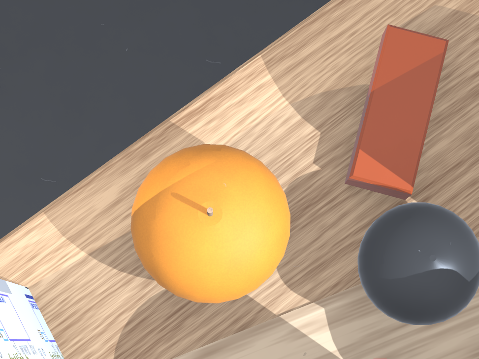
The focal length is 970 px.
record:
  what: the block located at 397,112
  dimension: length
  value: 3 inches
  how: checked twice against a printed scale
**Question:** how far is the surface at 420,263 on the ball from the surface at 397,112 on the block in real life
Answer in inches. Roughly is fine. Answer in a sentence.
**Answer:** I get 3 inches.

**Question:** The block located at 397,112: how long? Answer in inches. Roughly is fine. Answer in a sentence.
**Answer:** It's 3 inches long.

